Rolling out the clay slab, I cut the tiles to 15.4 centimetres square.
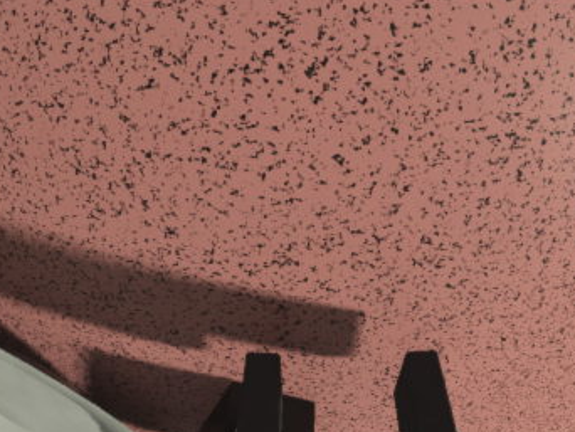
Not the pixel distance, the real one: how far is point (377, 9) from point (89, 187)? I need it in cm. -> 7.1 centimetres
